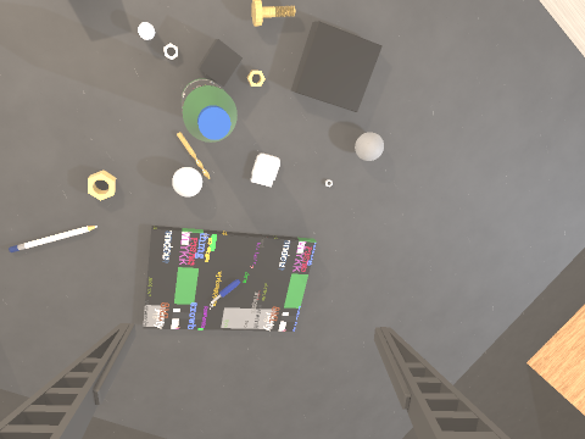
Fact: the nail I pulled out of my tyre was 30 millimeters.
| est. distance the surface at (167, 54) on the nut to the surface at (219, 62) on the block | 67 millimeters. |
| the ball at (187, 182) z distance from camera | 510 millimeters. |
